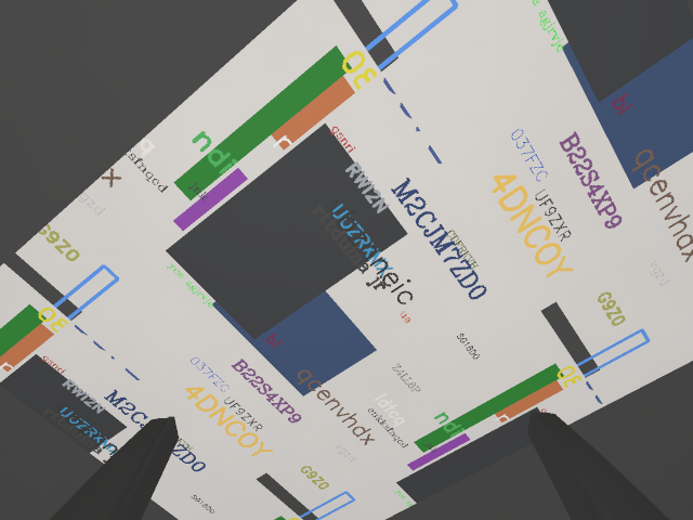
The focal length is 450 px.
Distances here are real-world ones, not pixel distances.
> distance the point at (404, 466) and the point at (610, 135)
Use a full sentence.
Going straight from the point at (404, 466) to the point at (610, 135) covers 17 centimeters.
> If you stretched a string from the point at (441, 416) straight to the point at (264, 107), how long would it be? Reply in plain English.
Straight-line distance, the point at (441, 416) to the point at (264, 107): 15.3 centimeters.
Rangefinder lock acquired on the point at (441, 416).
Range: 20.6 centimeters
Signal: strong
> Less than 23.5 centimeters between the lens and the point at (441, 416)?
yes
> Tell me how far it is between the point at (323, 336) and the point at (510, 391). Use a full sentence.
As the crow flies, the point at (323, 336) to the point at (510, 391) is 8.9 centimeters.
